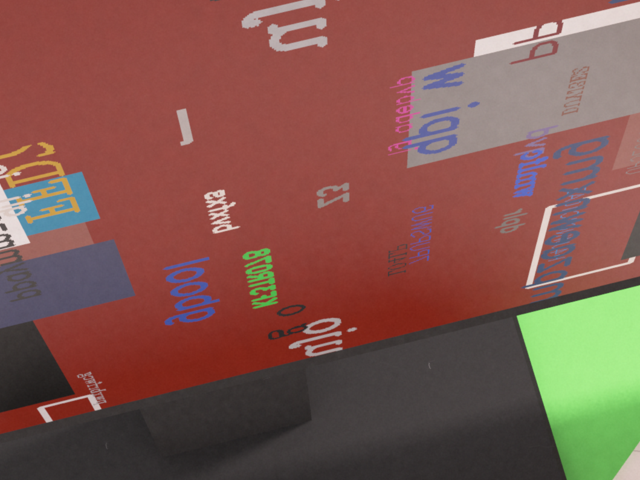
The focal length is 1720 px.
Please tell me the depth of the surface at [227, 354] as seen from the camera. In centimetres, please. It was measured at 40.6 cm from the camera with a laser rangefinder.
40.6

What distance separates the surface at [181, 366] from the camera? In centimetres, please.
40.5

